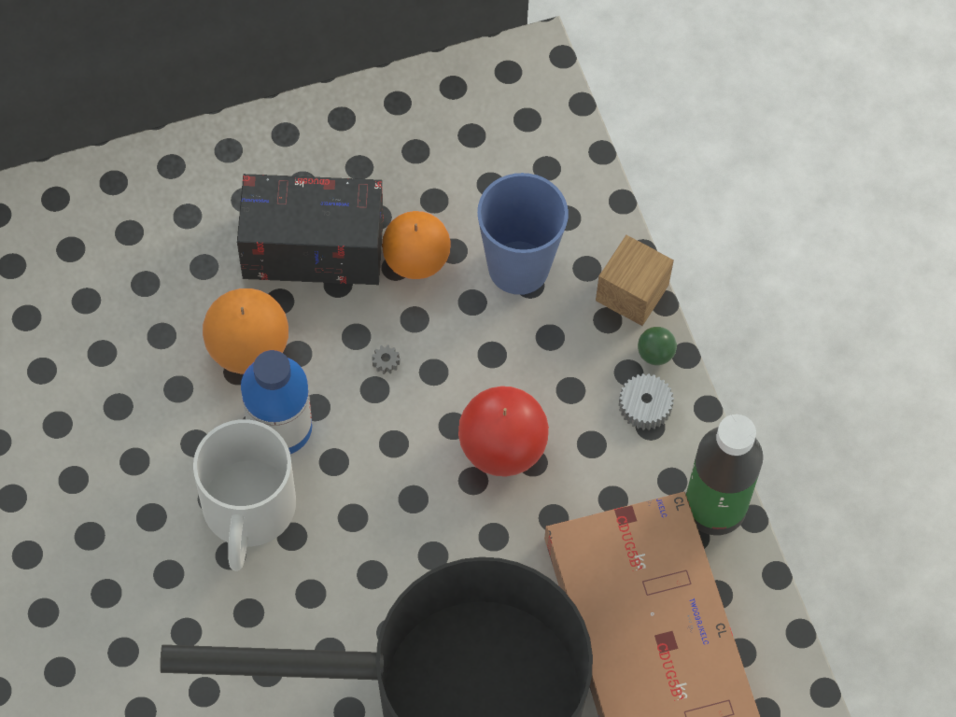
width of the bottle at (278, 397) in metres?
0.05 meters

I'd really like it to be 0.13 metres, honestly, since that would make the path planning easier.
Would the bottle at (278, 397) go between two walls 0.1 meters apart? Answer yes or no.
yes

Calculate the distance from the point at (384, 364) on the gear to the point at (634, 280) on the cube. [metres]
0.23 meters

